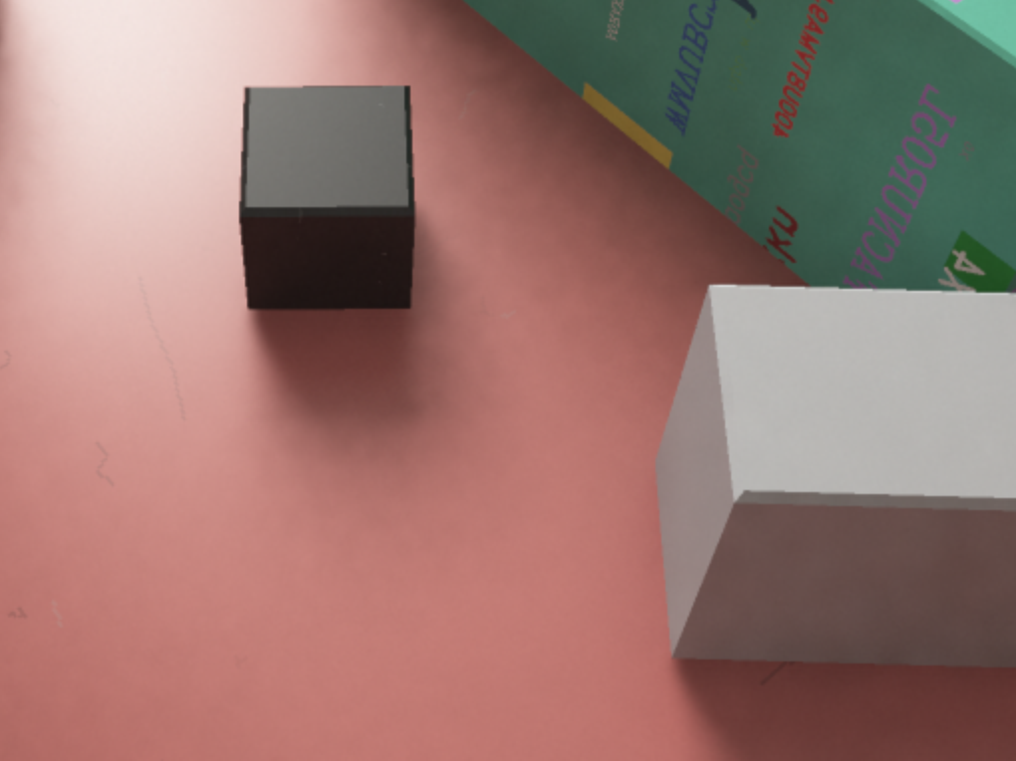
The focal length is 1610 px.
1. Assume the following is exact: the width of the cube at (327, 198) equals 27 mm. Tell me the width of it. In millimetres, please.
27 mm
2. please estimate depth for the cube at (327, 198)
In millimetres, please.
250 mm
